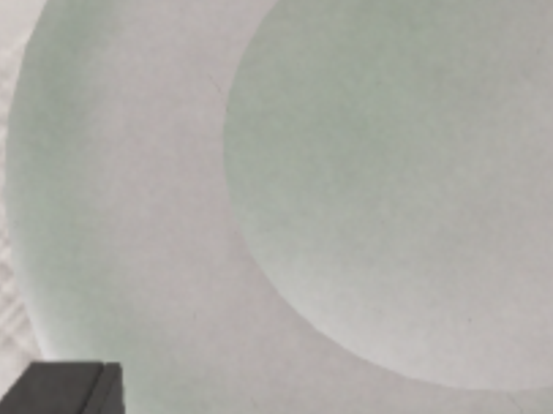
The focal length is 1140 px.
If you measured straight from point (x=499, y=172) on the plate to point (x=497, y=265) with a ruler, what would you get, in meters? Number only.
0.021
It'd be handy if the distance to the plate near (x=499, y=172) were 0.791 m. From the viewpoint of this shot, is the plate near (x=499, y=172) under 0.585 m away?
yes
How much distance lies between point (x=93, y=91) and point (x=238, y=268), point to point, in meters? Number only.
0.052
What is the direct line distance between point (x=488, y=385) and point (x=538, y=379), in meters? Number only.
0.01
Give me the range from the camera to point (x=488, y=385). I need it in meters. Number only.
0.225
